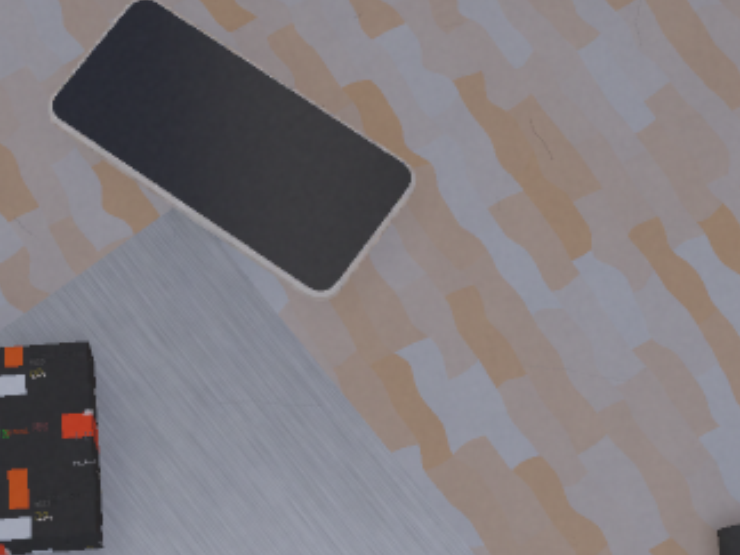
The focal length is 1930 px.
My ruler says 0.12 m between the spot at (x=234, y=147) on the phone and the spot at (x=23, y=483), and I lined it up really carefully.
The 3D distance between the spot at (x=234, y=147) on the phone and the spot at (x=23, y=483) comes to 0.12 m.
